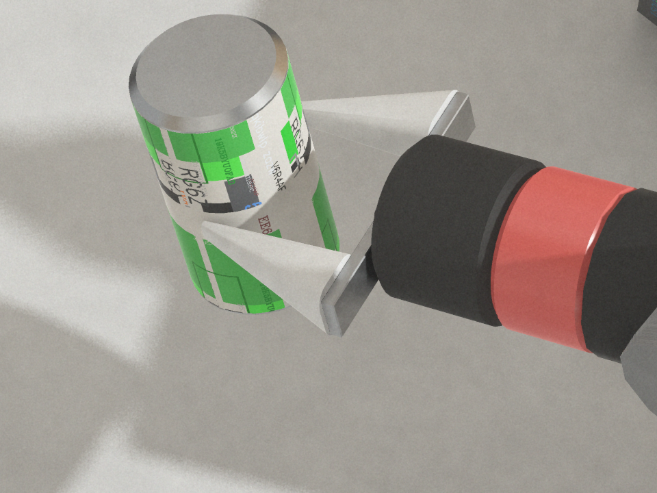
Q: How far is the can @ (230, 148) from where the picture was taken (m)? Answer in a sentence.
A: I'd say 1.26 m.
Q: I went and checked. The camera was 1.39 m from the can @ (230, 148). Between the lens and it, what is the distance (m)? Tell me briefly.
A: Depth: 1.39 m.
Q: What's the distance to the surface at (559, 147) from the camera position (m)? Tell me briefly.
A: 1.74 m from the camera.
